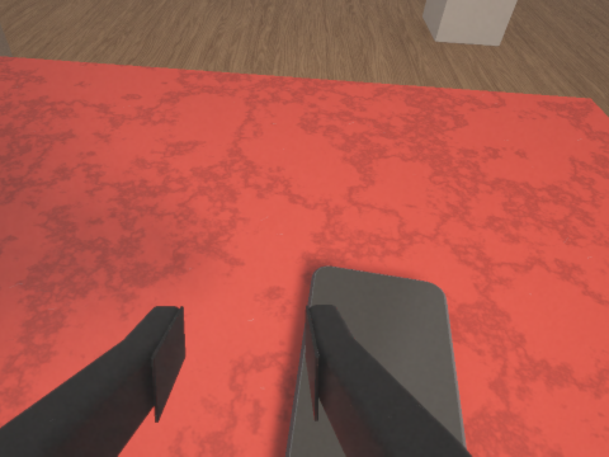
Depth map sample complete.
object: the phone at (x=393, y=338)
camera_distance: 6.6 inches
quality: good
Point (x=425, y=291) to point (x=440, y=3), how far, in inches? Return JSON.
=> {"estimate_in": 82.2}
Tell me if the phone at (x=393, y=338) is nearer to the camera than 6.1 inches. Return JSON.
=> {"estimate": false}
